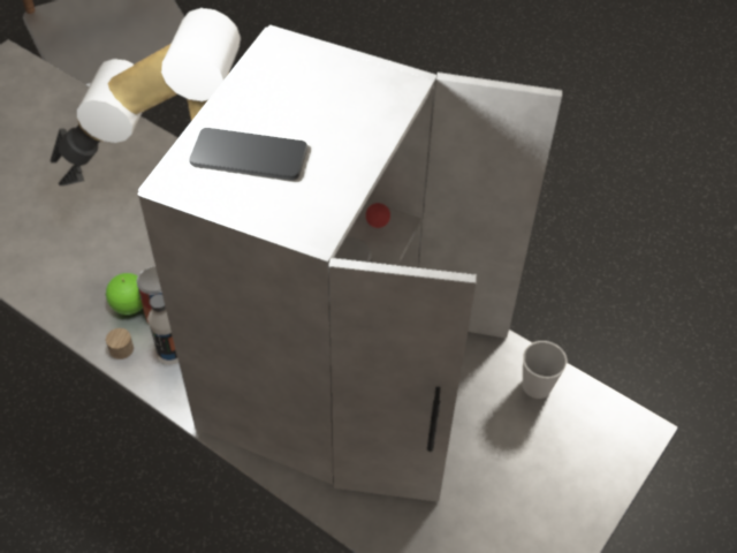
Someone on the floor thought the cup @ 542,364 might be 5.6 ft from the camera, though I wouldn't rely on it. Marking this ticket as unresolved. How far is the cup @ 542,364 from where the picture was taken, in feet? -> 6.2
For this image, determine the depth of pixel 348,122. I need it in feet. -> 4.7
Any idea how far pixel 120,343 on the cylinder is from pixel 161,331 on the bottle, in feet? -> 0.4
